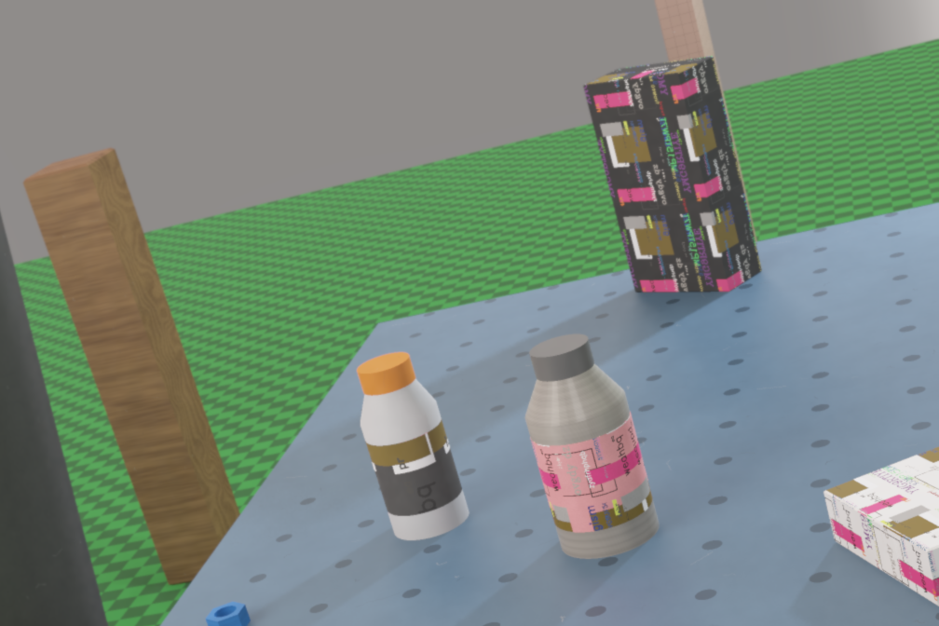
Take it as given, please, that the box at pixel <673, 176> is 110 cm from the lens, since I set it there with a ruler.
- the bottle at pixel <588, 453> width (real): 5 cm
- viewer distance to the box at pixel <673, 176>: 110 cm
